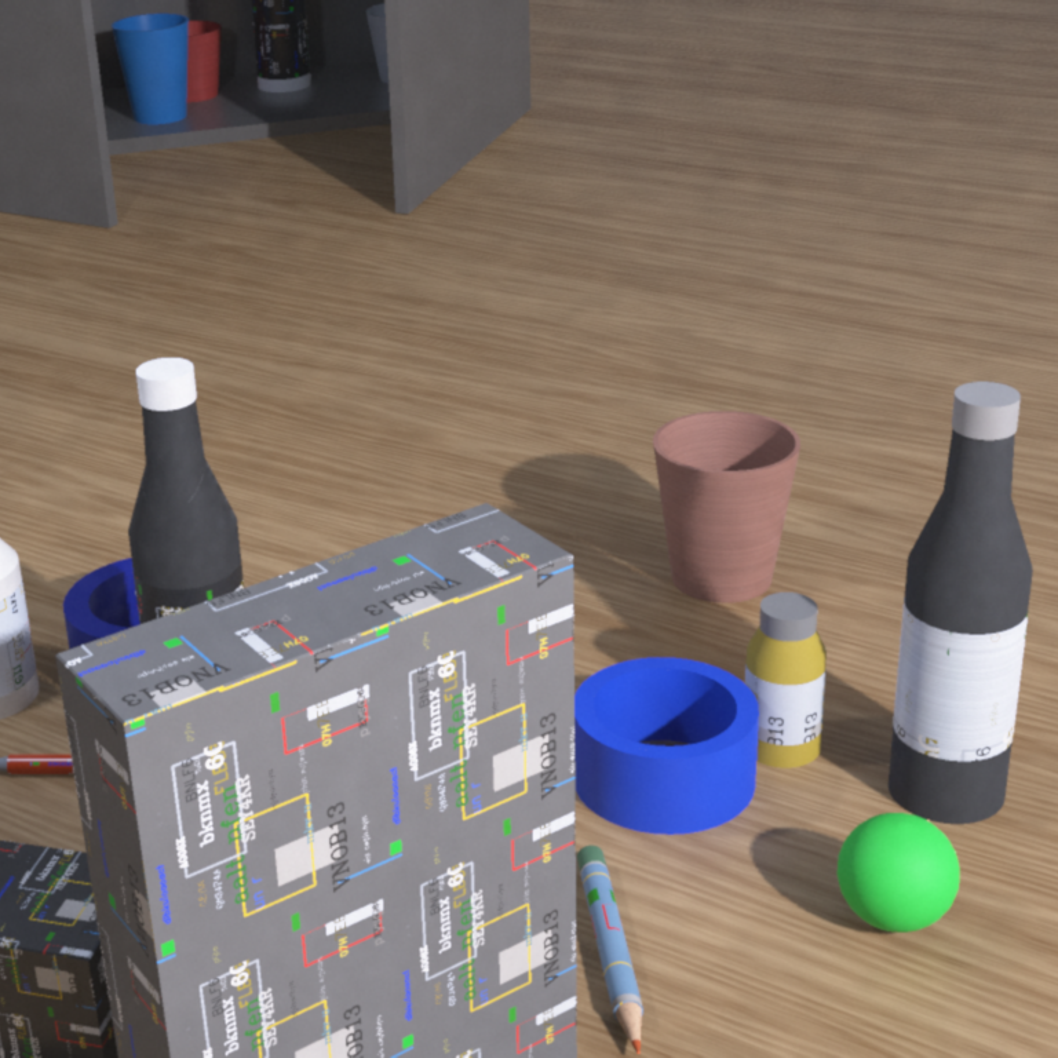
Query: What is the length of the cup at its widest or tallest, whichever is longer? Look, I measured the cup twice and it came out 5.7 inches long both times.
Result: 5.7 inches
